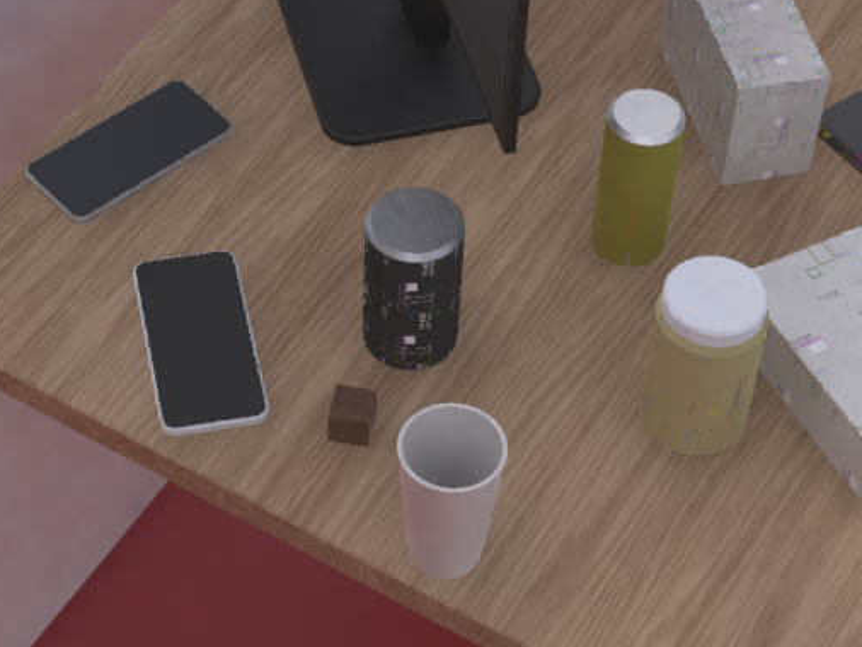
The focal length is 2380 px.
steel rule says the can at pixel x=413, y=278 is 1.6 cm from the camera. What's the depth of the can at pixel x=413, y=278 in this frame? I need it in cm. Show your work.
1.6 cm can't be right, so I'll go by the picture.
True size ≈ 6.4 cm
Edges: (363, 277), (460, 280)
Size in the image = √((460 − 363)² + (280 − 277)²) = 97 px
Distance from the camera = focal length × true size / size in the image = 2380 × 6.4 / 97 = 157.0 cm
